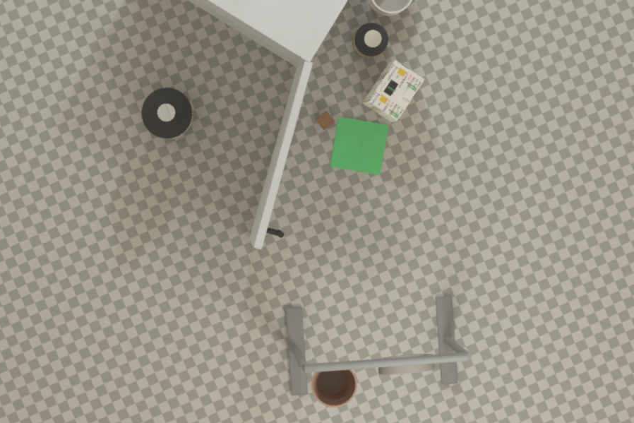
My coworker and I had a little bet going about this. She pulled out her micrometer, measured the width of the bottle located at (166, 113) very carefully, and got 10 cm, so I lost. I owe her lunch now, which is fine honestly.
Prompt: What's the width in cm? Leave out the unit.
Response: 10

